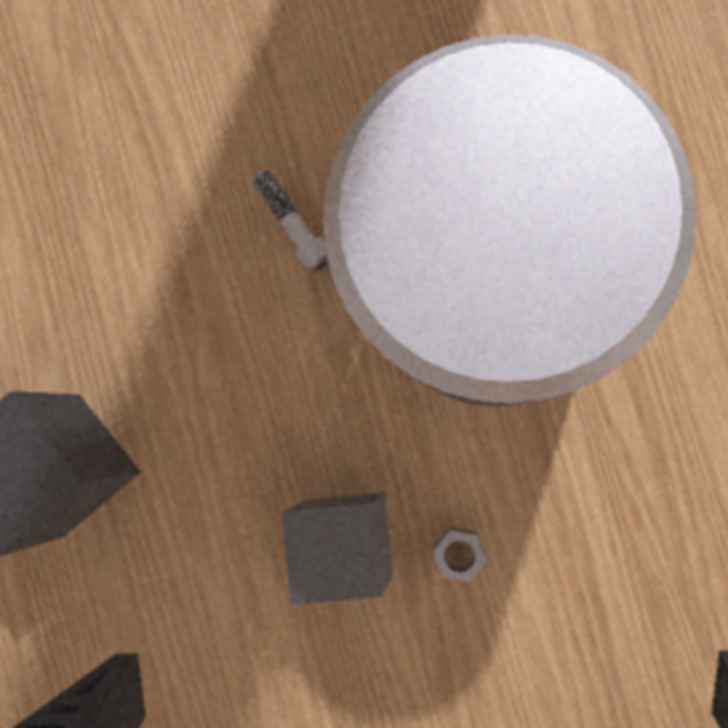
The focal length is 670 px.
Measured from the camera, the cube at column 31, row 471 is 0.22 meters away.
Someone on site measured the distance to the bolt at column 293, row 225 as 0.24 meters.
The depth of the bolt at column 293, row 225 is 0.24 meters.
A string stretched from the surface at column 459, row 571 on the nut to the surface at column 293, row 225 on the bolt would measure 0.13 meters.
